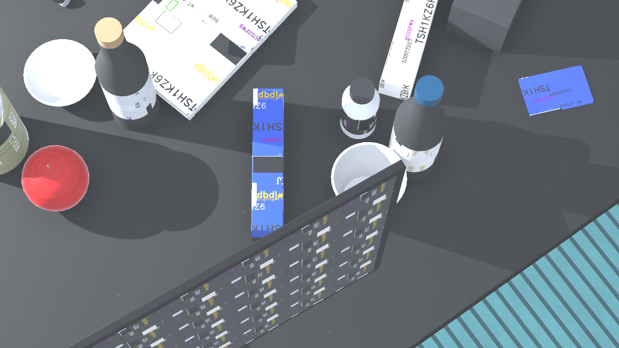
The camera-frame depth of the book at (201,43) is 59.1 inches.
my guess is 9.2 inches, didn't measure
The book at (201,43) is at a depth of 59.1 inches.
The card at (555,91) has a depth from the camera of 59 inches.
